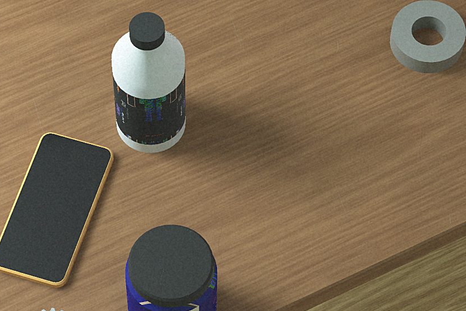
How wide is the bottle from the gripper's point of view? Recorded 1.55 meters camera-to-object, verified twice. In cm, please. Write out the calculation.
Depth ≈ 155.0 cm (as stated)
Edge pixels: (113, 83), (185, 82)
Span in pixels = √((185 − 113)² + (83 − 82)²) = 72 px
Focal length ≈ 1790 px
Actual span = depth × span in pixels ÷ focal length = 155.0 × 72 ÷ 1790 = 6.2 cm
